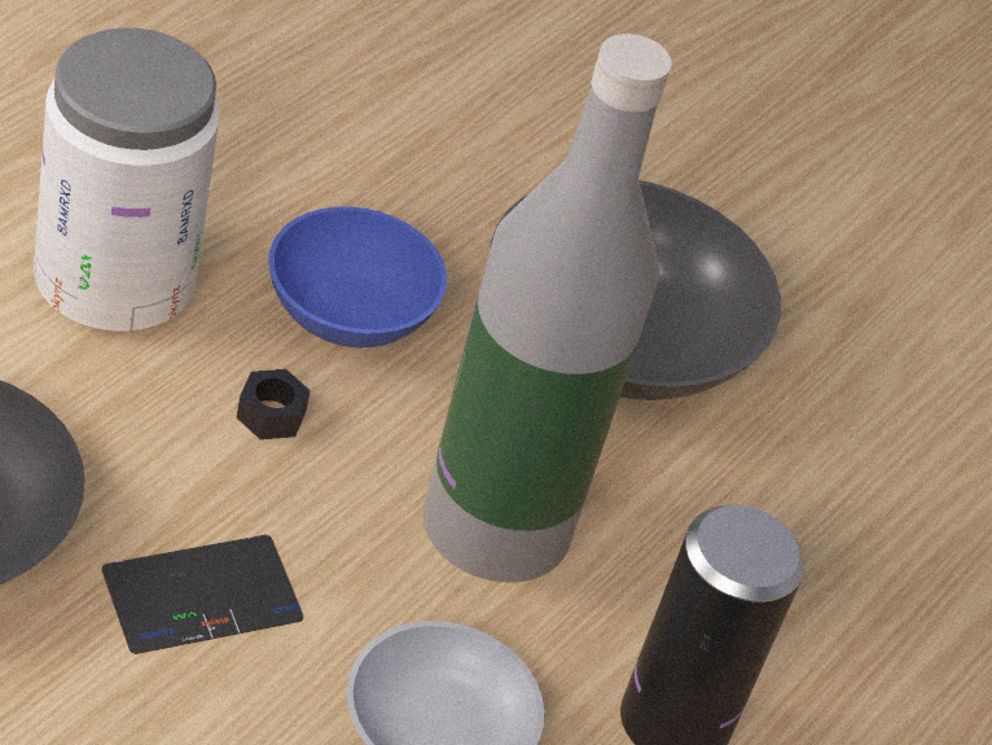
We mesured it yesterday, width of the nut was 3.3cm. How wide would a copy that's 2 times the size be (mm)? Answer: 66
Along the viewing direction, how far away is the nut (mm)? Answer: 1205
